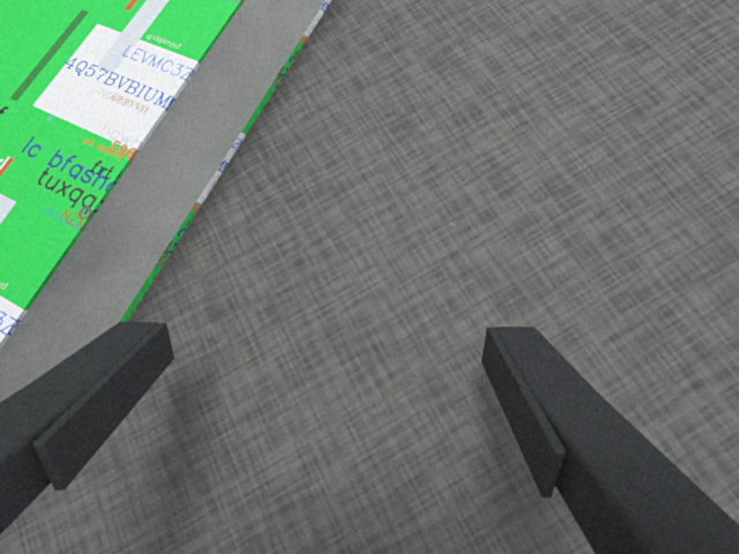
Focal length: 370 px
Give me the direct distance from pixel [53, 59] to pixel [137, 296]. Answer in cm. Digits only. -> 6.8
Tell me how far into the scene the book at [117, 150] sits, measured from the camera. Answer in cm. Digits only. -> 9
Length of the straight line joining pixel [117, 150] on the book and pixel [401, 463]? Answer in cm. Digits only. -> 10.6
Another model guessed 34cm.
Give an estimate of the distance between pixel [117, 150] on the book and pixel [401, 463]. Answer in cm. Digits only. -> 10.6
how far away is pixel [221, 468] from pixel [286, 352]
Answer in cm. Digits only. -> 3.4
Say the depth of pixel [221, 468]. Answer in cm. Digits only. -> 9.8
